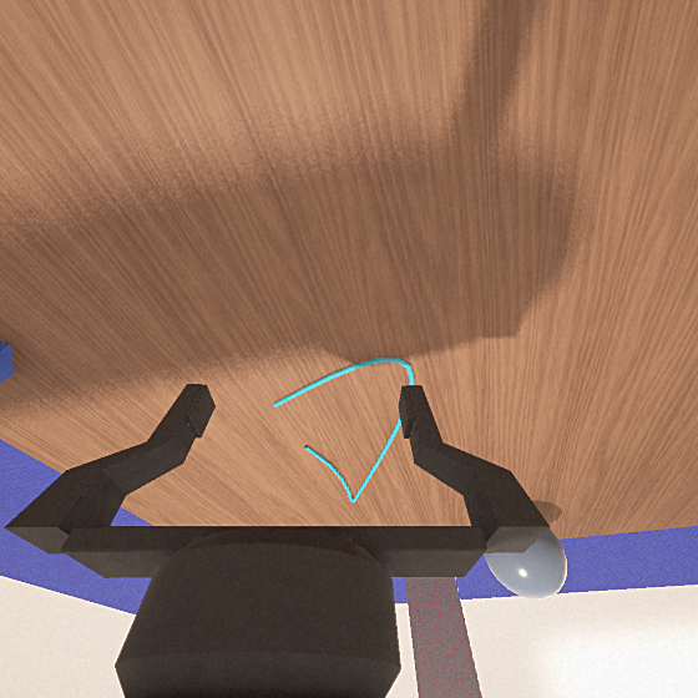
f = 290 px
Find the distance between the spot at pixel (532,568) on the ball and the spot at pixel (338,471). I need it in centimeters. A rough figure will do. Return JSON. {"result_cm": 18}
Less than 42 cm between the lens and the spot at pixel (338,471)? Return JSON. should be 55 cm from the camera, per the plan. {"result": true}
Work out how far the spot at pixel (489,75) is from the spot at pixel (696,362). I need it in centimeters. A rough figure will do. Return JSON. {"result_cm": 21}
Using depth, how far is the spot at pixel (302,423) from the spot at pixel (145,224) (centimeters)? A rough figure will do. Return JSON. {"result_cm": 15}
